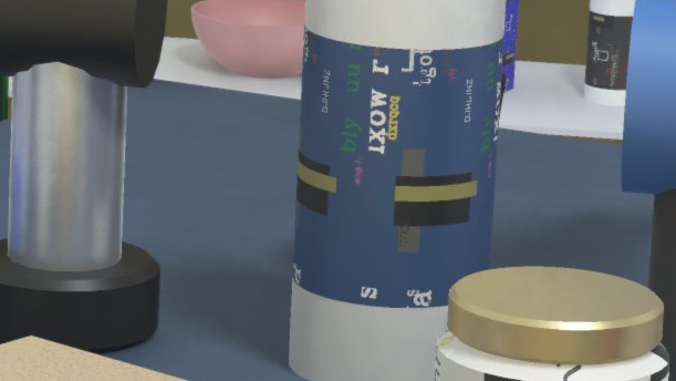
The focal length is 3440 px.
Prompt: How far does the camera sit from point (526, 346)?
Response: 116 centimeters

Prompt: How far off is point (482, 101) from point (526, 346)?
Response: 34.9 centimeters

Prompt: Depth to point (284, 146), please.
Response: 196.1 centimeters

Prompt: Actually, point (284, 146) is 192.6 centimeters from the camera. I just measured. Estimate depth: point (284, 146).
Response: 192.6 centimeters

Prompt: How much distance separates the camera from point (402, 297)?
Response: 147.3 centimeters

